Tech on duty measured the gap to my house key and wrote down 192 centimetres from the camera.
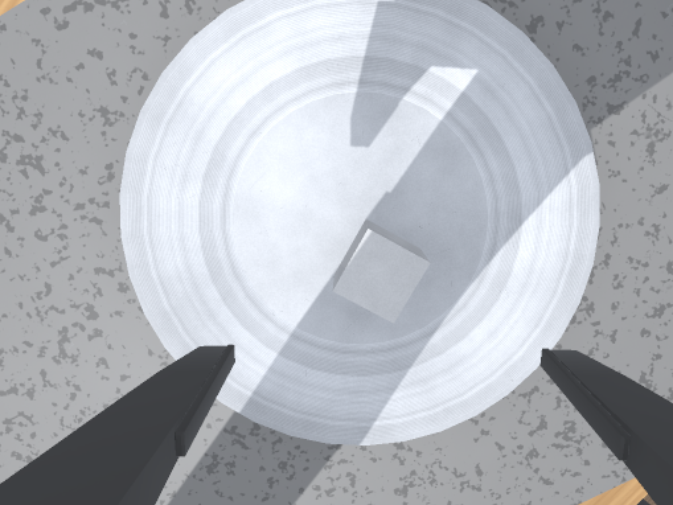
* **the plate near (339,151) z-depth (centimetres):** 22
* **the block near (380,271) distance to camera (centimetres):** 21
